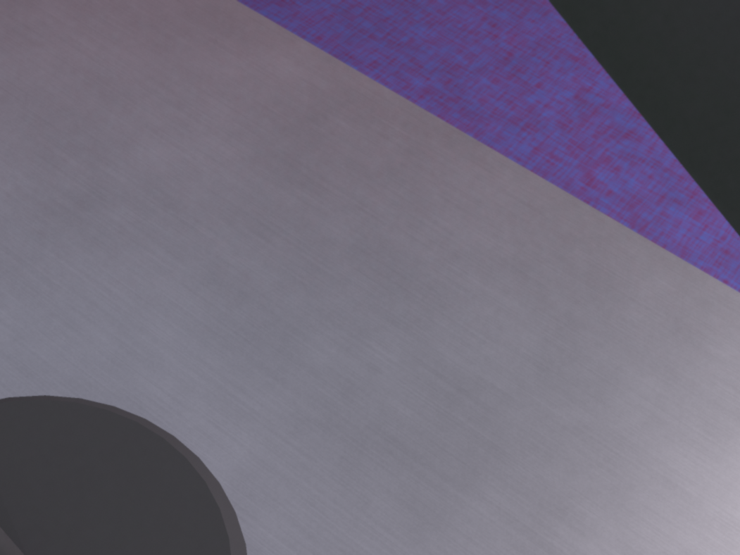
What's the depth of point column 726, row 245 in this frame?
about 165 centimetres
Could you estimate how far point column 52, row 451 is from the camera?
about 32 centimetres
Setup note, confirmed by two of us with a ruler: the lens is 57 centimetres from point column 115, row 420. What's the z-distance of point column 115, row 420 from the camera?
57 centimetres
